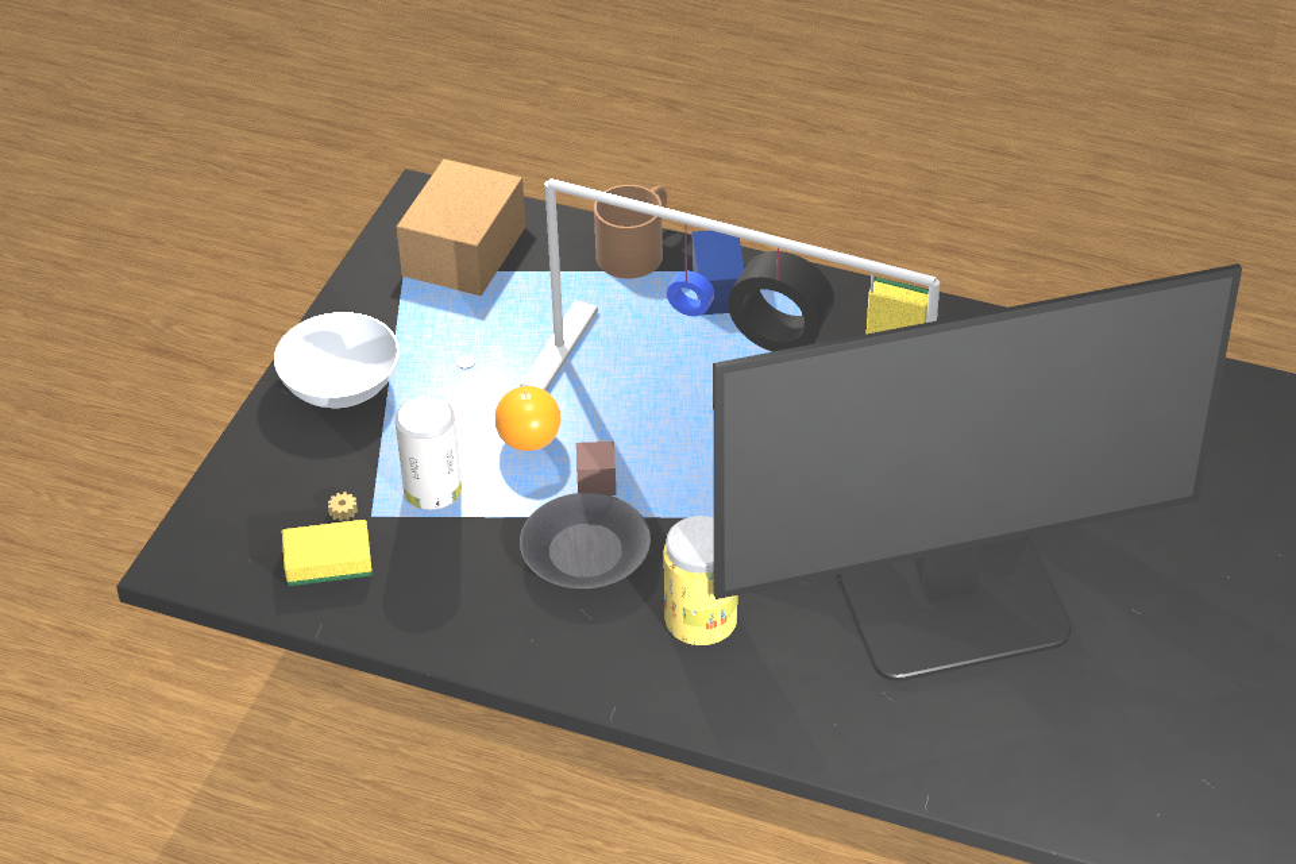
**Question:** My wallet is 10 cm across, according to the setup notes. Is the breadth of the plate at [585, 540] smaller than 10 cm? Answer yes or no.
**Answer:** no

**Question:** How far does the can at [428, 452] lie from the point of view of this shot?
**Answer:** 286 cm

